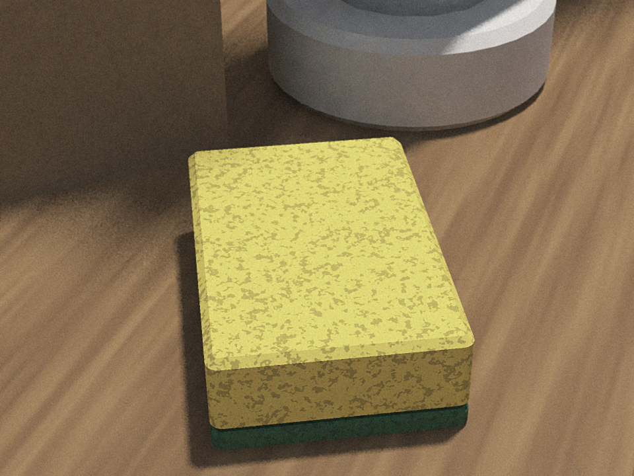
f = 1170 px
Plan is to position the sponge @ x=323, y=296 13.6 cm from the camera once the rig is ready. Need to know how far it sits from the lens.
about 28.7 cm
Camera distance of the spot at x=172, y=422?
about 29.2 cm
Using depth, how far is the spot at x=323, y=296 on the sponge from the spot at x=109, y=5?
about 12.5 cm
